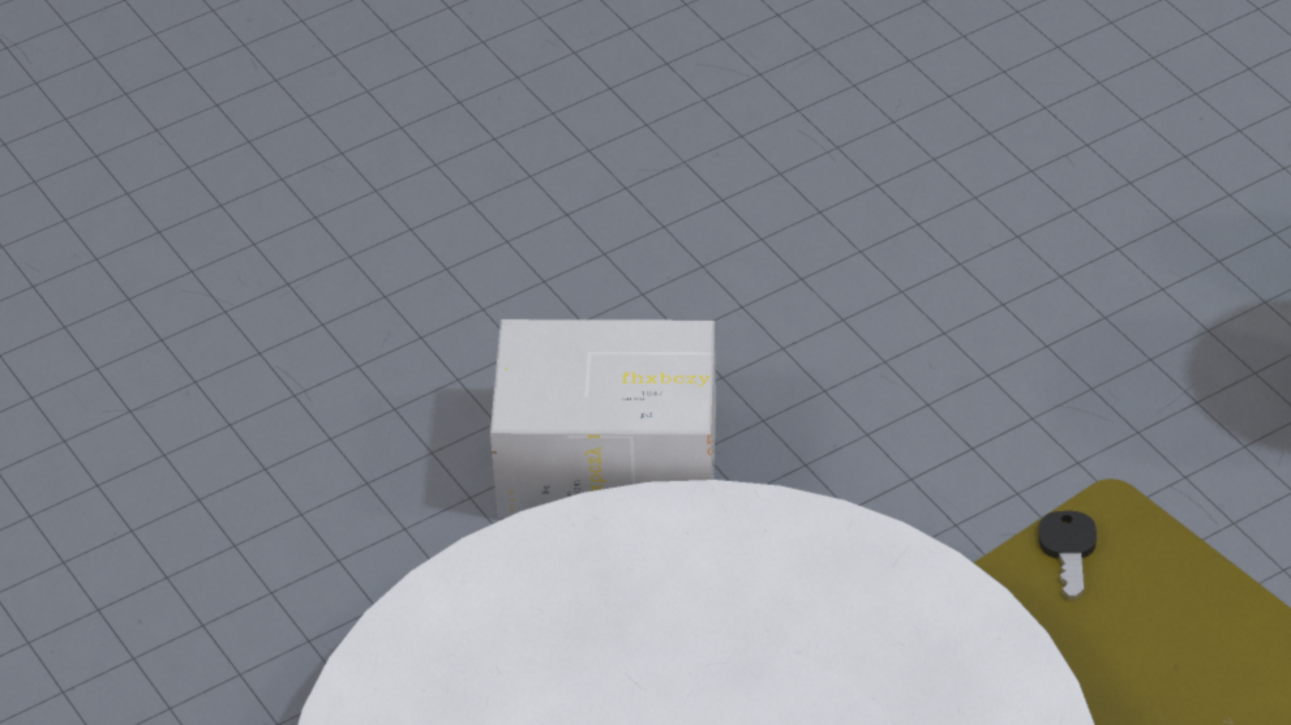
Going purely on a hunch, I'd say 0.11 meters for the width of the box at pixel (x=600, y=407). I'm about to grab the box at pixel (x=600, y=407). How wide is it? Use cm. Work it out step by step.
Depth ≈ 119.4 cm
Edges: (492, 419), (715, 419)
Apparent size = 715 - 492 = 223 px
Focal length ≈ 3530 px
Real size = depth × apparent size / focal length = 119.4 × 223 / 3530 = 7.5 cm
